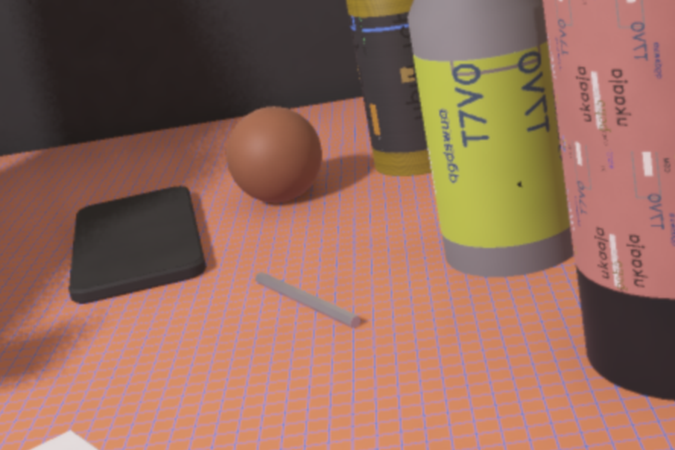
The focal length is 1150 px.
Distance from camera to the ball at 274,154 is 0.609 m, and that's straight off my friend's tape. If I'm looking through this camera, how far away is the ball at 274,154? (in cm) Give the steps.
Distance ≈ 60.9 cm (from the question)
Answer: 60.9 cm
